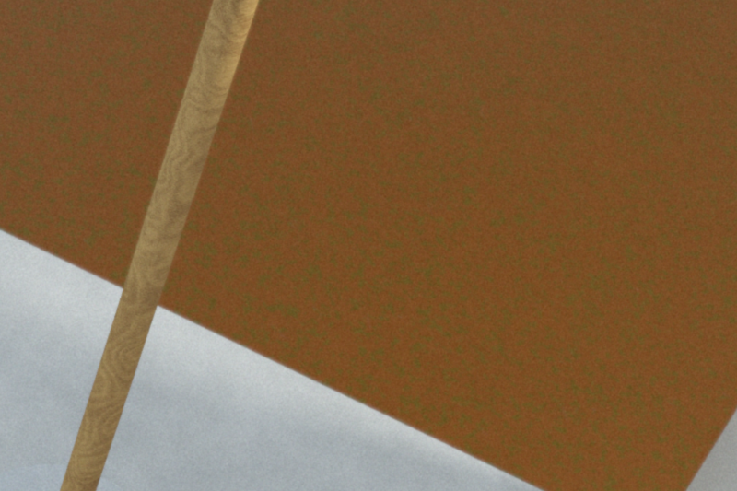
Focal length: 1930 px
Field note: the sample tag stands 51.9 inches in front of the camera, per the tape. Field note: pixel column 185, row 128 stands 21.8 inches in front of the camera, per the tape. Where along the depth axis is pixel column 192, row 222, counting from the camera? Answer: 87.7 inches
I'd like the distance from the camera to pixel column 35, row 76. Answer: 92.1 inches
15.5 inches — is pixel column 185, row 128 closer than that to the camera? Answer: No
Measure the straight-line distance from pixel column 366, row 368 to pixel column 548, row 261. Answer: 13.9 inches
